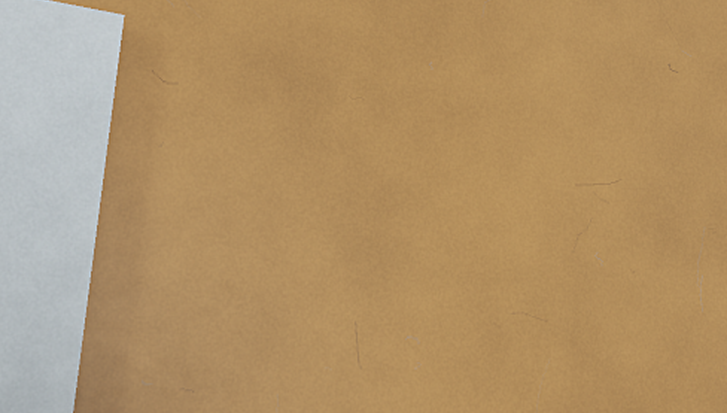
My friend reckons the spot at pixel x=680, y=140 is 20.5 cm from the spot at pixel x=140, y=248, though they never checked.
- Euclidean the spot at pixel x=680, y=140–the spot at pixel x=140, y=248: 15.7 cm
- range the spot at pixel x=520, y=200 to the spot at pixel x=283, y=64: 7.2 cm
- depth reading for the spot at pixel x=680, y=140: 26.9 cm
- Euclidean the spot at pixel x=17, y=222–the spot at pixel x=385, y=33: 10.4 cm
